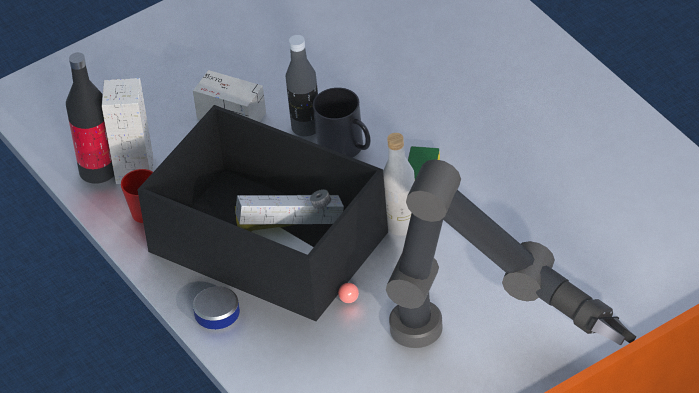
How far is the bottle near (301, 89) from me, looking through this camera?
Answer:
532 cm
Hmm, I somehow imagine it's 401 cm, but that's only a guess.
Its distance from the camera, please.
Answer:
532 cm
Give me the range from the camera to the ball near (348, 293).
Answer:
506 cm
